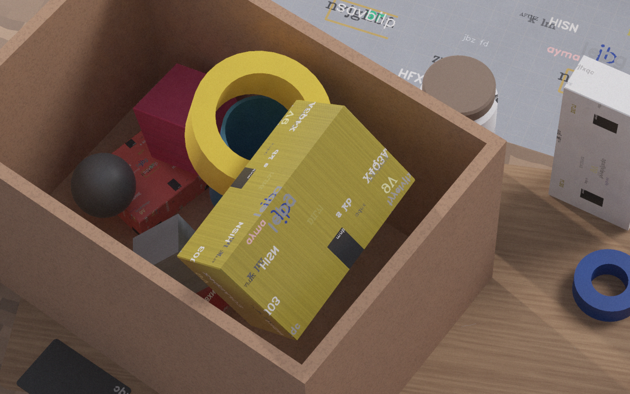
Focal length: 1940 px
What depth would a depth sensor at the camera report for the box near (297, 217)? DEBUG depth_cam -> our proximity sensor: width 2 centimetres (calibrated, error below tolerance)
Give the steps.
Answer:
Actual span: about 11.2 cm
Edge pixels: (241, 172), (355, 260)
Apparent span = sqrt((355 - 241)^2 + (260 - 172)^2) = 144 px
Distance = focal length * actual span / apparent span = 1940 * 11.2 / 144 = 150.9 cm
